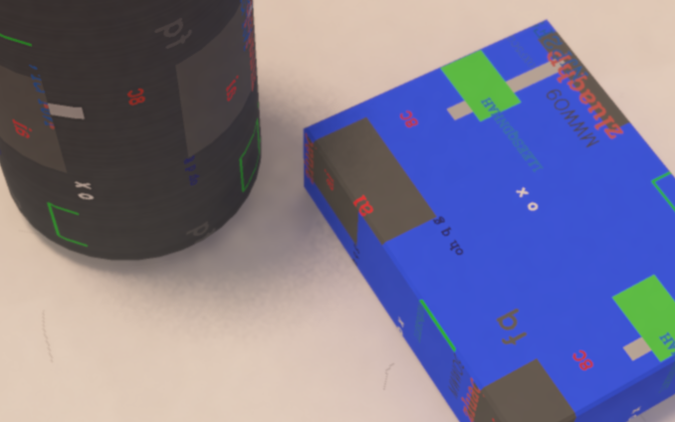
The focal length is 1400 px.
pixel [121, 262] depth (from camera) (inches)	13.2
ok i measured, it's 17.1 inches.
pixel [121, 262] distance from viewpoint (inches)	17.1
